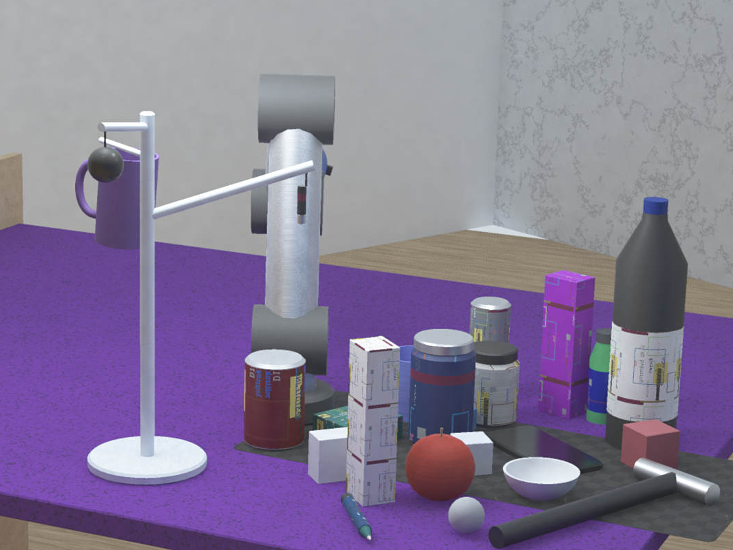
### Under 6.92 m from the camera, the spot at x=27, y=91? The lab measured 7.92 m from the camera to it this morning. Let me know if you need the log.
No.

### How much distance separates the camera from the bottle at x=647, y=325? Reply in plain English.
The distance between the lens and the bottle at x=647, y=325 is 3.21 m.

